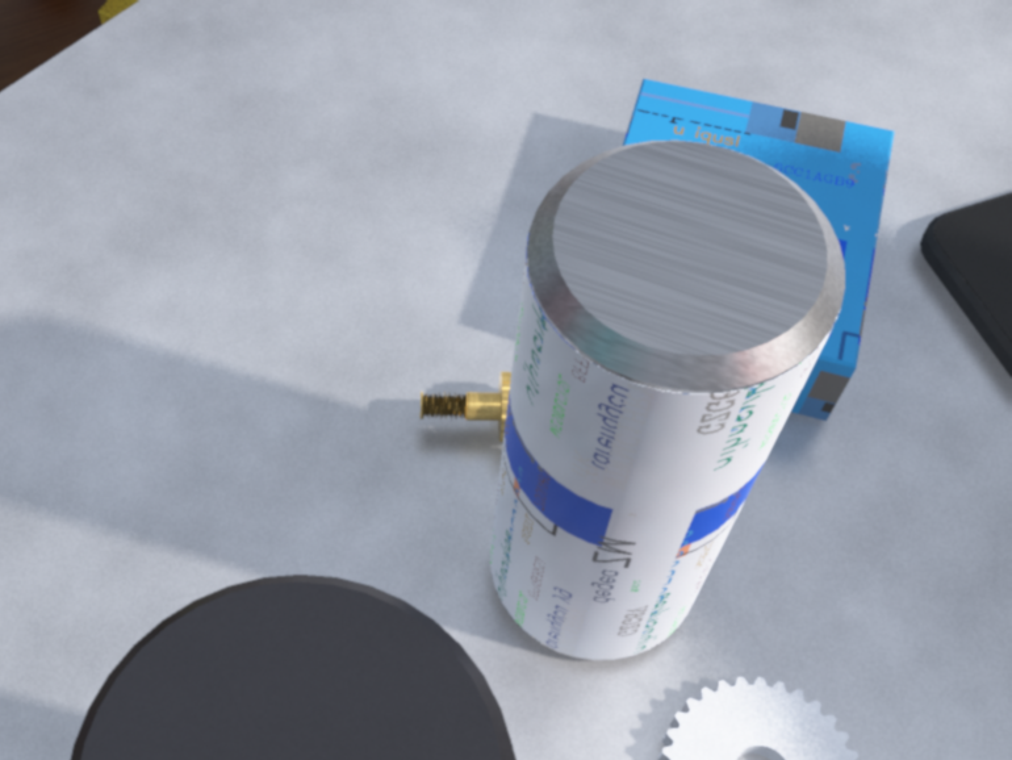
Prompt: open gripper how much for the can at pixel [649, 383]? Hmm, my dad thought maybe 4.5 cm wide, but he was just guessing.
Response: 5.1 cm

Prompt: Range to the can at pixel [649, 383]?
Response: 19.5 cm

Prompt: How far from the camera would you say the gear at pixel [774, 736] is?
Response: 28.8 cm

